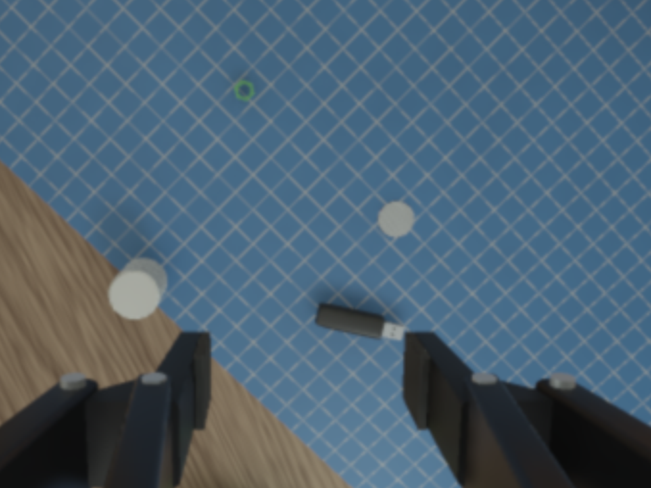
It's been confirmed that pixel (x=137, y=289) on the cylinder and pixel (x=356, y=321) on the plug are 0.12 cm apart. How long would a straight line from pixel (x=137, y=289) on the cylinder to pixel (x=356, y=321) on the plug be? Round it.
It looks closer to 0.12 m, so I'd double-check that 0.12 cm.
